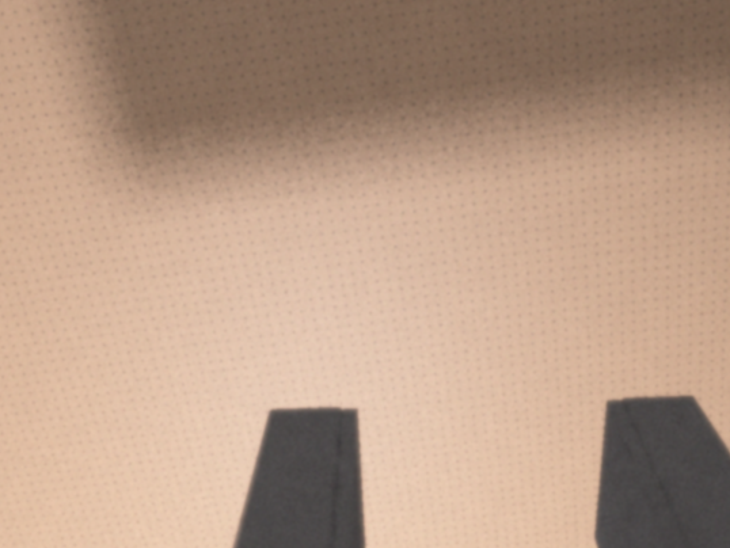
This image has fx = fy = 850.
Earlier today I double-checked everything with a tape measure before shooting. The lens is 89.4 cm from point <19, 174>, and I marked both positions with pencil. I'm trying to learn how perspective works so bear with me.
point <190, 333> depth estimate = 97.1 cm
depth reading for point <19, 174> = 89.4 cm
